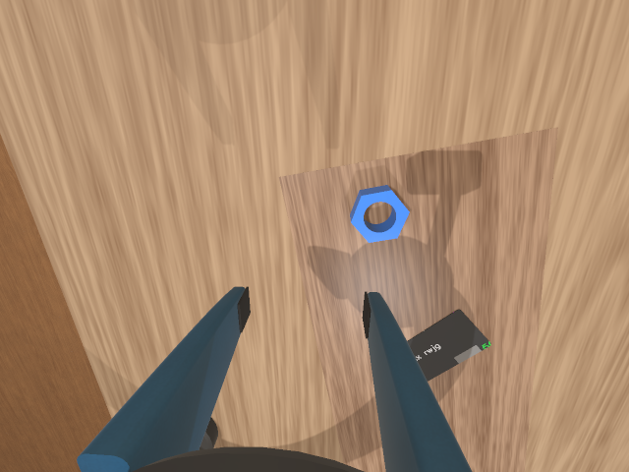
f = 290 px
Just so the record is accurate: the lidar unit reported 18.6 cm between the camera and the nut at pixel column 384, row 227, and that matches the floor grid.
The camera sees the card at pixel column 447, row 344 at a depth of 22.6 cm.
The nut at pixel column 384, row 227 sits 18.6 cm from the camera.
